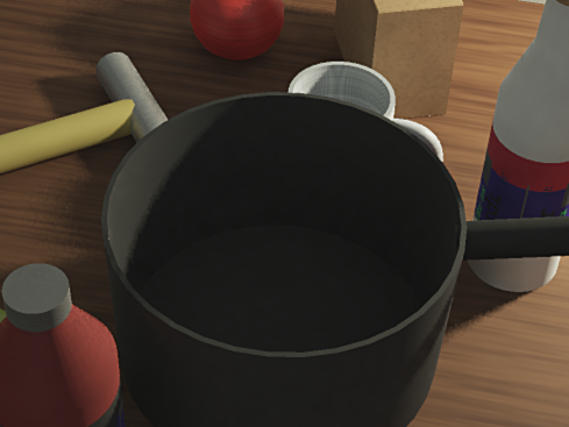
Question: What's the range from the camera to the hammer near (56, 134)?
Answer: The hammer near (56, 134) sits about 87.2 cm away.

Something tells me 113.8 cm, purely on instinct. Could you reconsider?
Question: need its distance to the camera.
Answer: 87.2 cm from the camera.

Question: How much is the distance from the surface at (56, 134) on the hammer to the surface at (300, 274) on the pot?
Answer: Estimated: 19.7 cm.

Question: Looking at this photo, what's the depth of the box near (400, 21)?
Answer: 86.2 cm, roughly.

